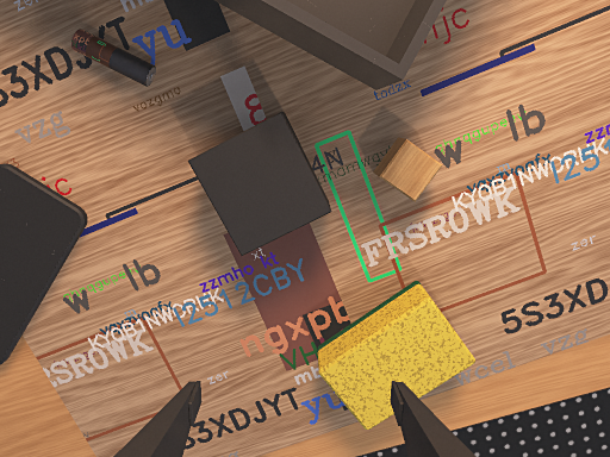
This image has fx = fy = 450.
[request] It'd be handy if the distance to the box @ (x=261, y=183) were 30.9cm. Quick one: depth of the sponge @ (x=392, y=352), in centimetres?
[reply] Its depth is about 30.5cm.
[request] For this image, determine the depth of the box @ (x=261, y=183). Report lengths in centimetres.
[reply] 26.8cm.
